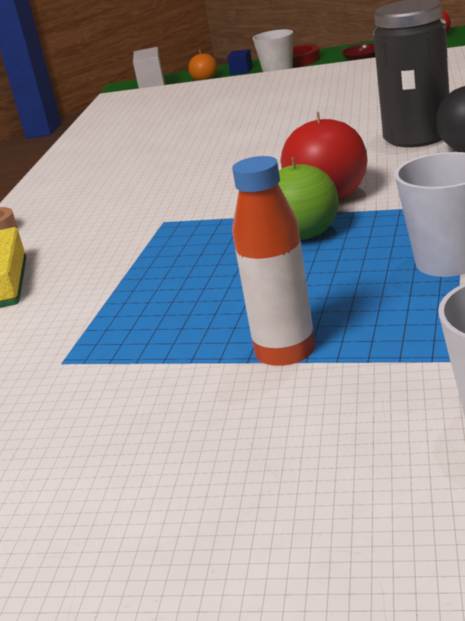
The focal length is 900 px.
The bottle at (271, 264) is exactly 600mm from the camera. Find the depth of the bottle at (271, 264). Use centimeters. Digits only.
60
